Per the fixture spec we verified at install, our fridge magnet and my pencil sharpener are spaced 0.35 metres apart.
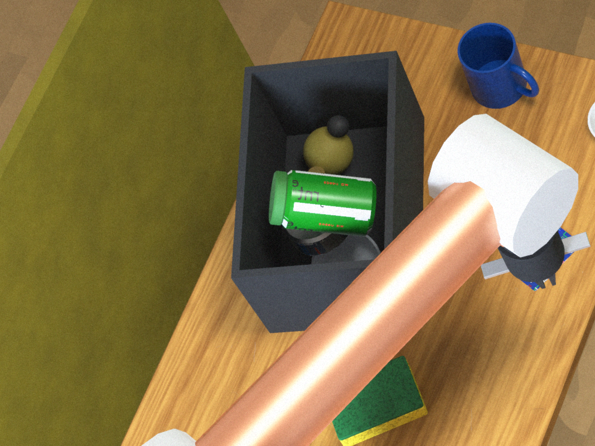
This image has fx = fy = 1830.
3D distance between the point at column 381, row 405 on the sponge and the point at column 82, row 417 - 0.62 metres
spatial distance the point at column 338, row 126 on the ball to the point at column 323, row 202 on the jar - 0.18 metres
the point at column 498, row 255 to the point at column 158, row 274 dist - 0.66 metres
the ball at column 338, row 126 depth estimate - 2.37 metres
